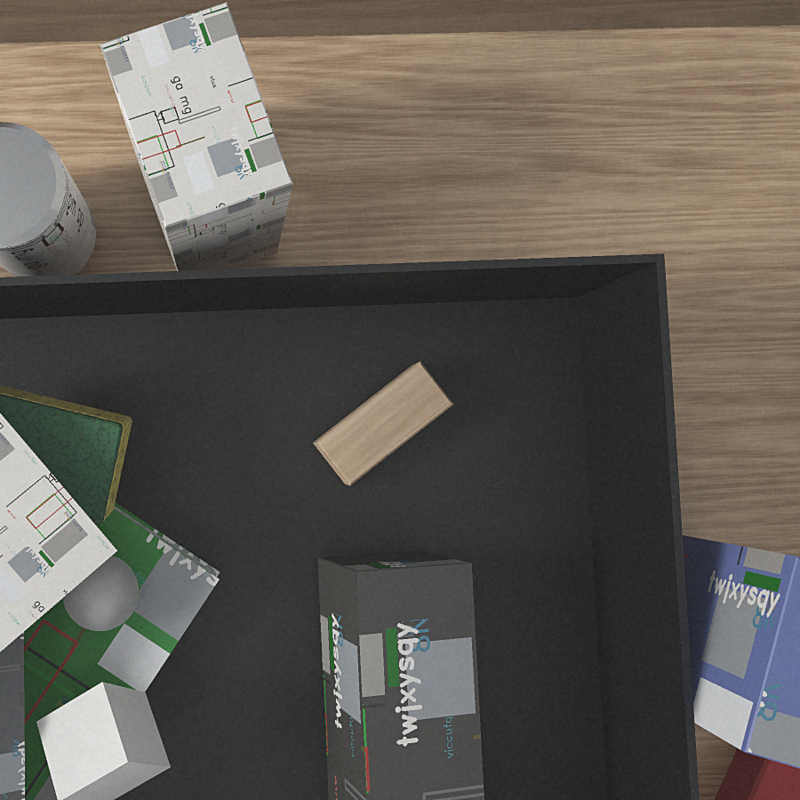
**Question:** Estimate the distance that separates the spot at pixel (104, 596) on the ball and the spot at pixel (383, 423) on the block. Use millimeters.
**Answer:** 194 mm

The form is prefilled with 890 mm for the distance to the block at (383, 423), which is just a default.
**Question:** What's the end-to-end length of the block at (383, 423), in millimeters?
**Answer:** 81 mm

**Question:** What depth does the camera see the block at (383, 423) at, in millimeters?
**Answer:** 589 mm

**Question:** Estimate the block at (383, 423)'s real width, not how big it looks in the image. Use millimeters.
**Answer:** 33 mm

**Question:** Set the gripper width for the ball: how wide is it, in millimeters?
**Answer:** 41 mm

